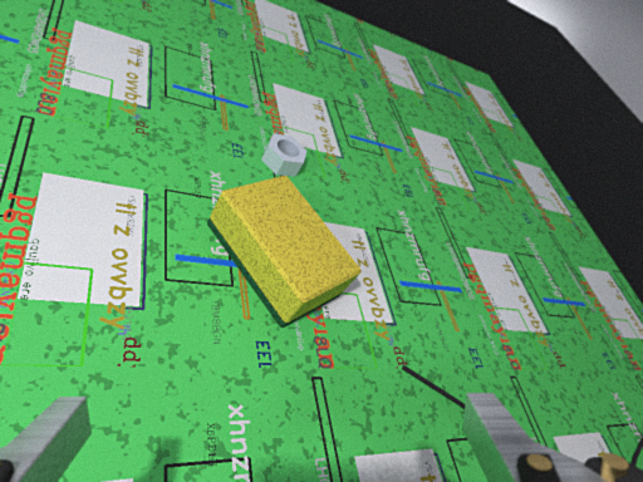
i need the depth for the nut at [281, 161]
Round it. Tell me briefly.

Depth: 0.39 m.

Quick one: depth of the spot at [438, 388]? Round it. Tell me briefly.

I'd estimate 0.33 m.

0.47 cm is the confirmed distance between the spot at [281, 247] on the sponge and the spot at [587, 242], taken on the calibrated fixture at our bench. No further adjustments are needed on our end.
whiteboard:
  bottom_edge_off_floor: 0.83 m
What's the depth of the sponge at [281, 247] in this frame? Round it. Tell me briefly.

The camera is 0.3 m from the sponge at [281, 247].

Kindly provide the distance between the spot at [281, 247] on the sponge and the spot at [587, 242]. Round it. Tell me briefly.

I think there's been a mix-up: it looks like 0.47 m, not 0.47 cm.

